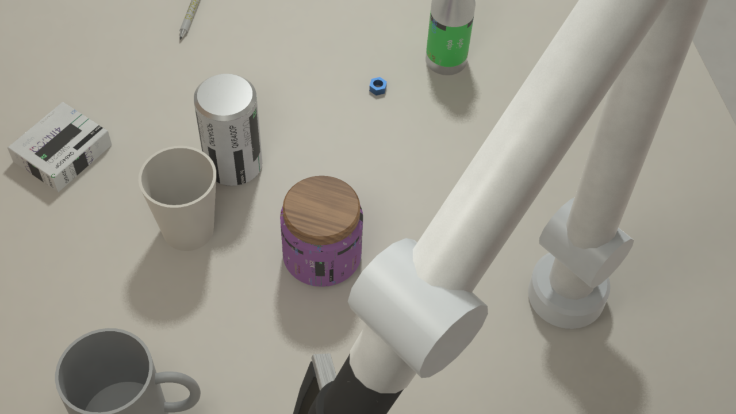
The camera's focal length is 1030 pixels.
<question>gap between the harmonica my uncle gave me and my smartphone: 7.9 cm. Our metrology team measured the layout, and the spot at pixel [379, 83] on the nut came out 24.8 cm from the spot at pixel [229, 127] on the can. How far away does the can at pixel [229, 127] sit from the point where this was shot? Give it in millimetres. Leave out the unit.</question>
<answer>1077</answer>
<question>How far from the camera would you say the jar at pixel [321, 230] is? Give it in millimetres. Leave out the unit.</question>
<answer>1021</answer>
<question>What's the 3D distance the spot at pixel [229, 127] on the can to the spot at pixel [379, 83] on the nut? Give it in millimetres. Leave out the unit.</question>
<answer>248</answer>
